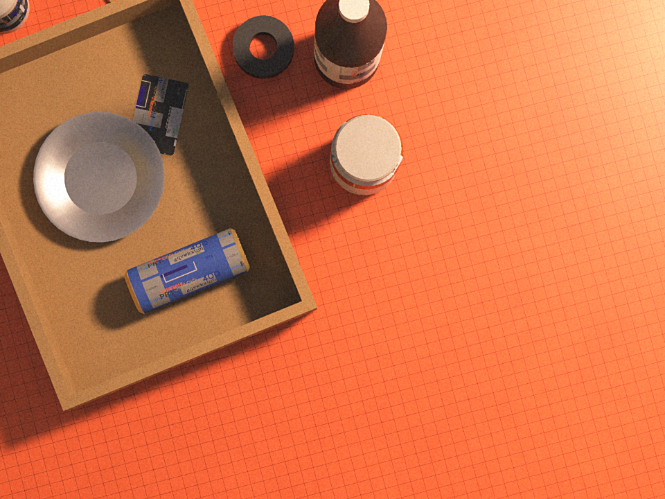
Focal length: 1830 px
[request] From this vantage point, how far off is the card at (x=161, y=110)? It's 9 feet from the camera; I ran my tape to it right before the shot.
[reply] 9 feet
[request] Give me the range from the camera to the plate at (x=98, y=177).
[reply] ~9 feet
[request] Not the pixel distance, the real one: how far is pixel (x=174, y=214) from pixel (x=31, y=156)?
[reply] ~0.8 feet
